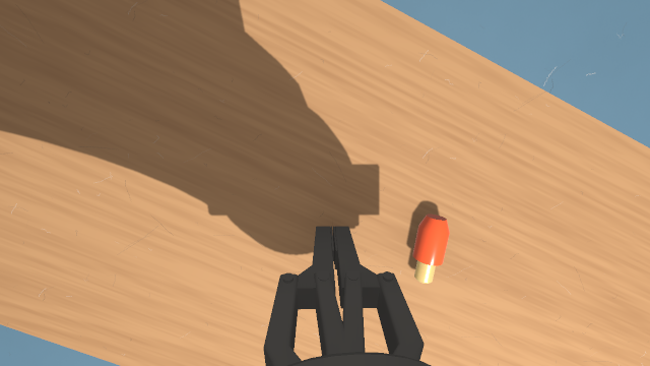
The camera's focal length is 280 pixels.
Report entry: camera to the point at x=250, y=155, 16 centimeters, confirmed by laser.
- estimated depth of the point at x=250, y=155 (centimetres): 16
